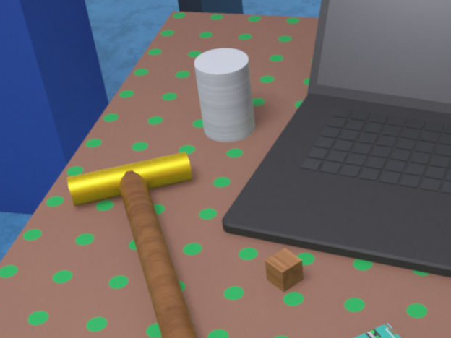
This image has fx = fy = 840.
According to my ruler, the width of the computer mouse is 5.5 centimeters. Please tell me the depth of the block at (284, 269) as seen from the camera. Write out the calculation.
True size: about 3.2 cm
Edge pixels: (268, 280), (301, 259)
Apparent size = sqrt((301 - 268)^2 + (280 - 259)^2) = 39 px
Distance from the camera = focal length * true size / apparent size = 840 * 3.2 / 39 = 68.9 cm
